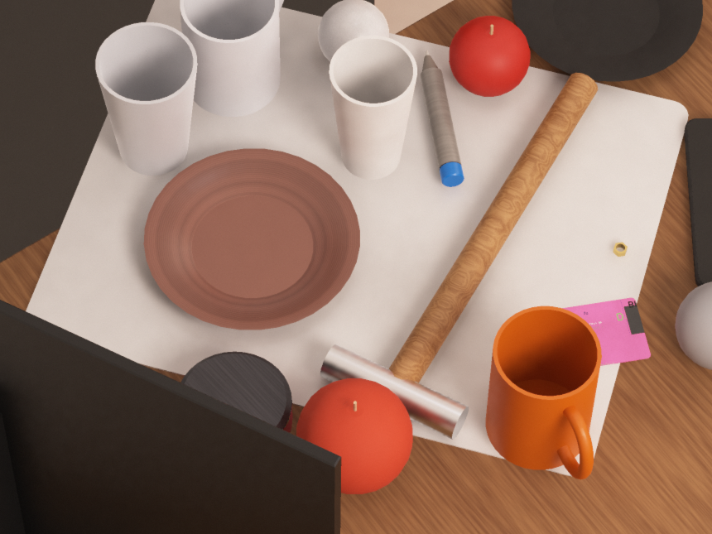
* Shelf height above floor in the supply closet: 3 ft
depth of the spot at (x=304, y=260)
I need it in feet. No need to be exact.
It's about 7 ft away.
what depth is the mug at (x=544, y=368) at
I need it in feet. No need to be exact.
It's 7 ft away.
